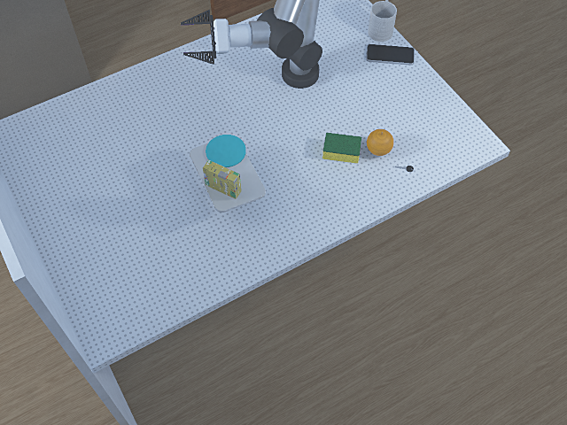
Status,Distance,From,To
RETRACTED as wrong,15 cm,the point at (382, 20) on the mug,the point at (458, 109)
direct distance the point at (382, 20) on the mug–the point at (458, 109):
35 cm.
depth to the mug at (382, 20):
207 cm.
